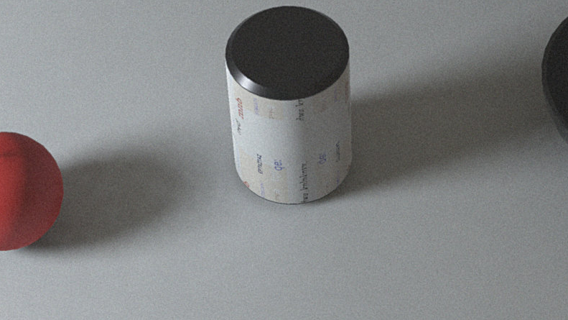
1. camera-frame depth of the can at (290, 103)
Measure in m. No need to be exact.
1.12
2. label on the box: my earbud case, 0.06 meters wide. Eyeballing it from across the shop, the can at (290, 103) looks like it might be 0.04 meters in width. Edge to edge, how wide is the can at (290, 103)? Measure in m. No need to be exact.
0.07
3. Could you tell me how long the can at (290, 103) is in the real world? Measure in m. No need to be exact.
0.13
